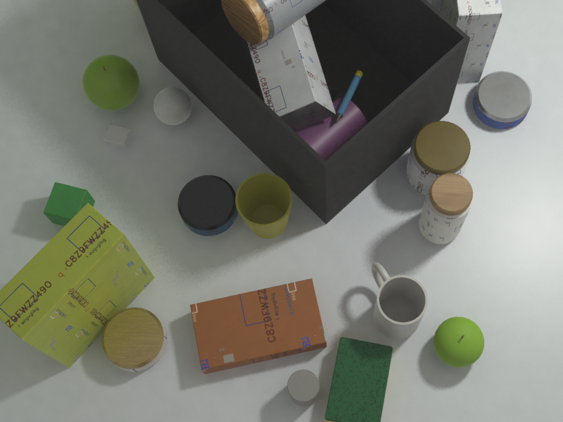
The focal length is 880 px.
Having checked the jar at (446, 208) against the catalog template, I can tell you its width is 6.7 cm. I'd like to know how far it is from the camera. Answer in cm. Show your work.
Physical size ≈ 6.7 cm, as given
Opposite edges: (424, 201), (466, 215)
Size in pixels = √((466 − 424)² + (215 − 201)²) = 44 px
Distance from the camera = focal length × physical size ÷ size in pixels = 880 × 6.7 ÷ 44 = 134.0 cm
